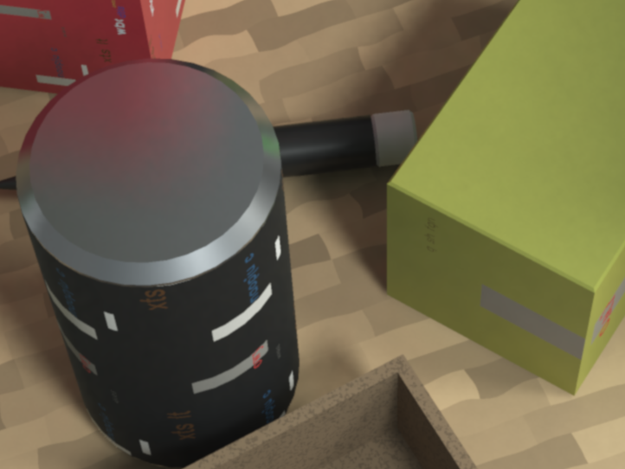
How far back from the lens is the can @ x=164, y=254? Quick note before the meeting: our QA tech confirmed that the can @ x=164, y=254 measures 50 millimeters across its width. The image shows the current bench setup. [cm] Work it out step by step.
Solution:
Physical size = 5.0 cm (given)
Edges: (49, 298), (285, 221)
Apparent size = sqrt((285 - 49)**2 + (298 - 221)**2) = 248 px
Focal length ~ 1990 px
Distance = focal length * physical size / apparent size = 1990 * 5.0 / 248 = 40.1 cm
